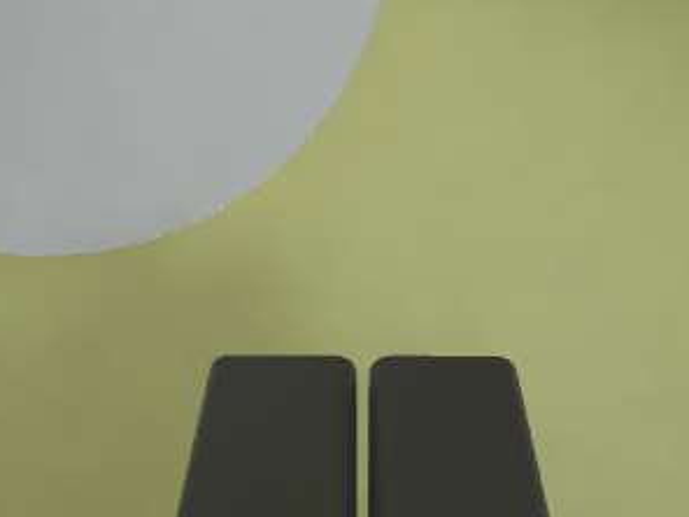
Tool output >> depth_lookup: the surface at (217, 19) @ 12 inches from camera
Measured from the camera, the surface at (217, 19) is 12 inches away.
